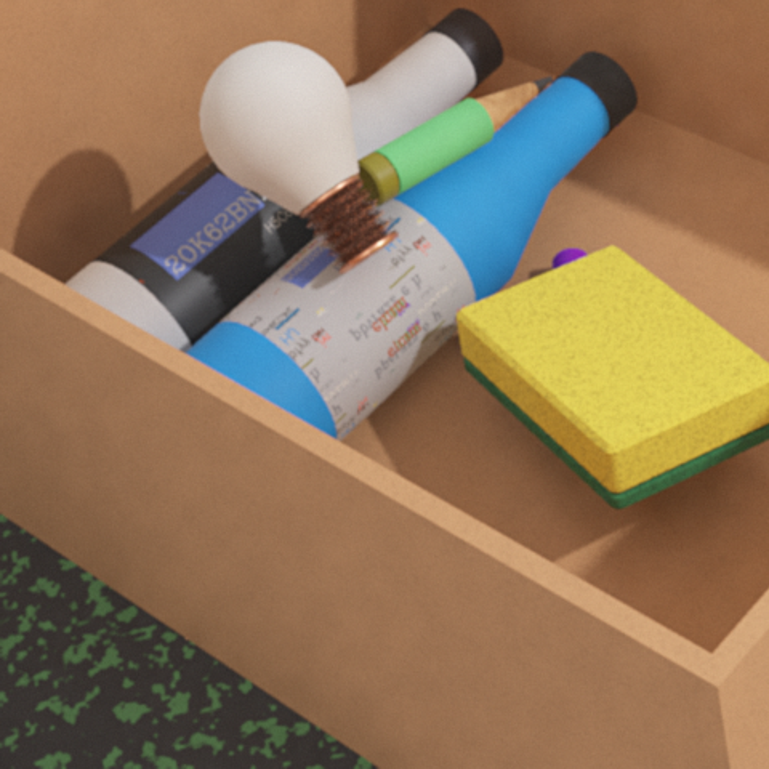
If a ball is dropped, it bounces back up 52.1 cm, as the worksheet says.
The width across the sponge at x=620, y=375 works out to 7.2 cm.
